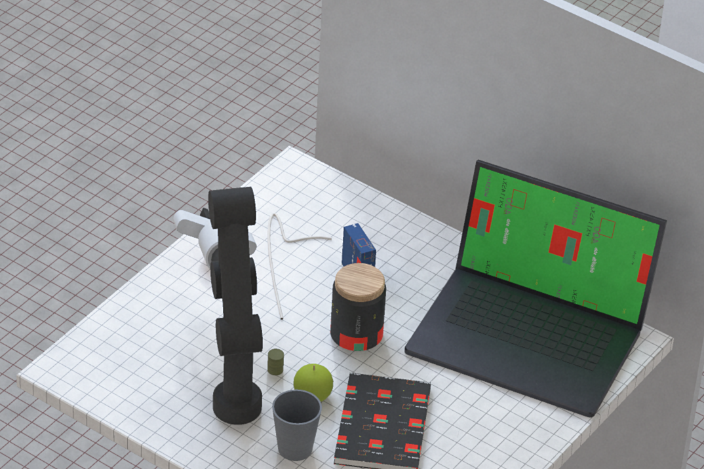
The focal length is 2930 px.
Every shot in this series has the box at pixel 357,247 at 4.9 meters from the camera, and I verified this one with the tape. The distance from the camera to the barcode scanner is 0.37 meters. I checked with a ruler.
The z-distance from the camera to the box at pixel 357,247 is 4.9 meters.
